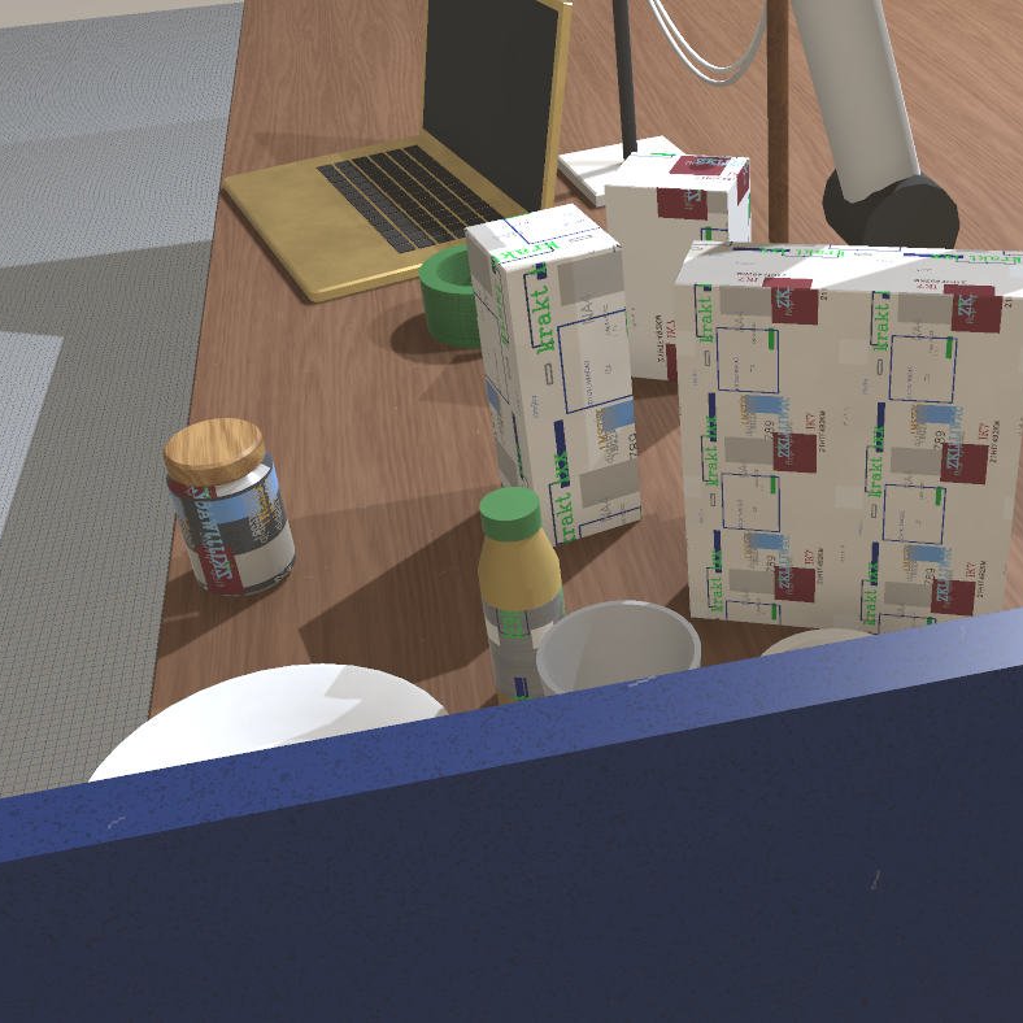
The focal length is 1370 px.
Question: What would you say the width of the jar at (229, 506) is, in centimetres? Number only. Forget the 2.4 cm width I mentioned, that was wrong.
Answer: 6

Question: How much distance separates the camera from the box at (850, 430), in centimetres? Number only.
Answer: 71.1

